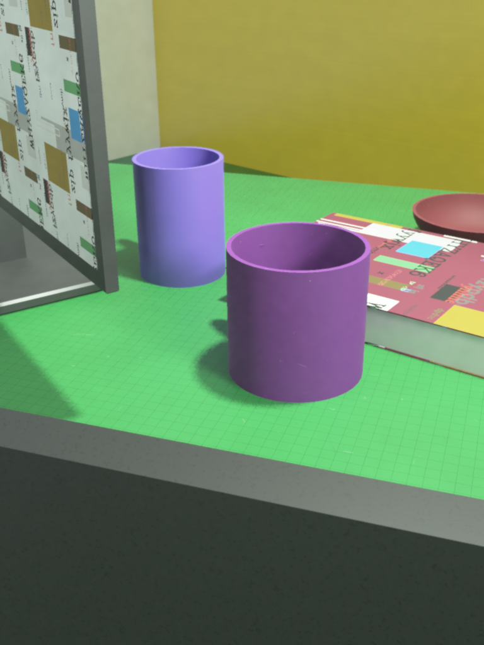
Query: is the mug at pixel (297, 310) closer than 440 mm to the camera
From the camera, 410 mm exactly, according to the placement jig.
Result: yep
